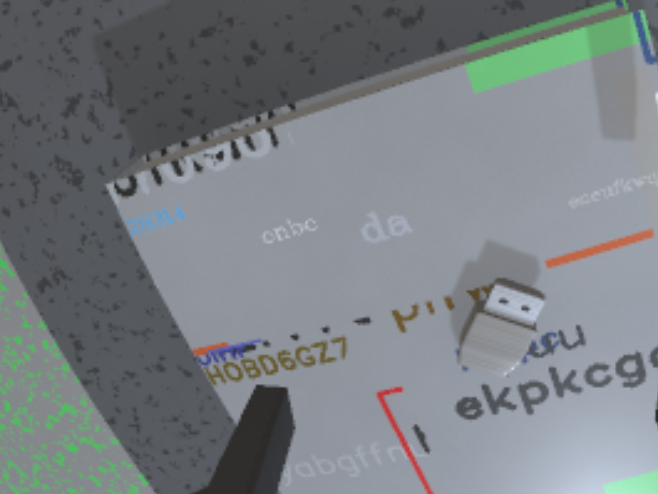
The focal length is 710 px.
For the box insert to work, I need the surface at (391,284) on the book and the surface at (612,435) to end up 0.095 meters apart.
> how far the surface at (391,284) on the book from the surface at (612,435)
0.084 meters
